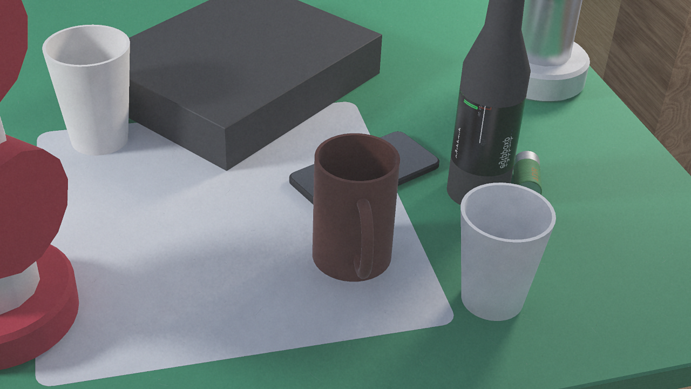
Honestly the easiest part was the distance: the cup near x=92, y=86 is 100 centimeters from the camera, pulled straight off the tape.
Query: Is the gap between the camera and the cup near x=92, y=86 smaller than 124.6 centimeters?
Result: yes
